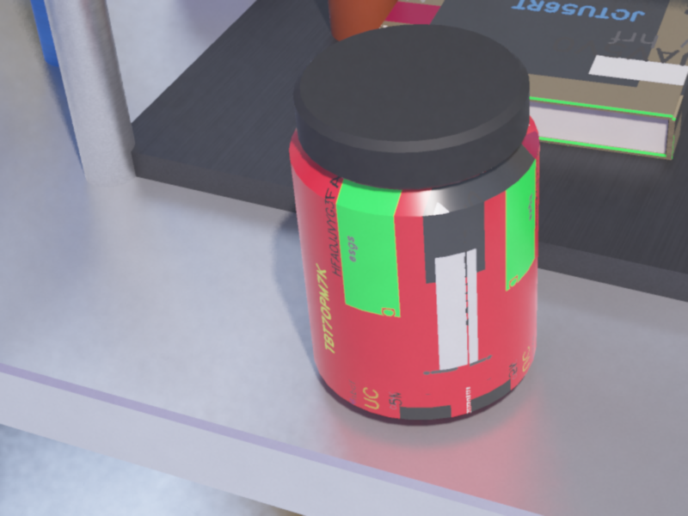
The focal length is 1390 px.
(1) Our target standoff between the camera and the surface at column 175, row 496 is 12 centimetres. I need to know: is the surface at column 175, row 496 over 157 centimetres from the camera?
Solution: No.
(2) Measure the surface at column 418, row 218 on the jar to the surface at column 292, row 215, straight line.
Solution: ~14 centimetres.
